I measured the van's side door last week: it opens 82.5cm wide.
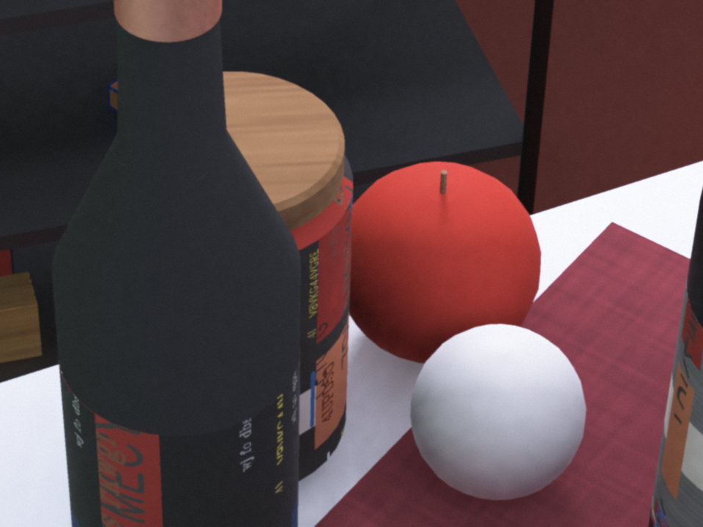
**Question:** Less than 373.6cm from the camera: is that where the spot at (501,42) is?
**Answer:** yes

